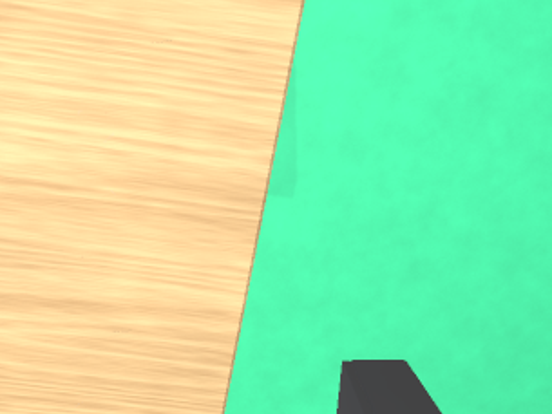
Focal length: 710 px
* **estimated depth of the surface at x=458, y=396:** 133 centimetres
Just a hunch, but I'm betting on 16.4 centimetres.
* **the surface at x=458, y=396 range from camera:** 133 centimetres
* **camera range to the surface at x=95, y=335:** 38.3 centimetres
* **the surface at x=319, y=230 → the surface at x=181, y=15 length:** 86.4 centimetres
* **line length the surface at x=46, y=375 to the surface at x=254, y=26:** 22.2 centimetres
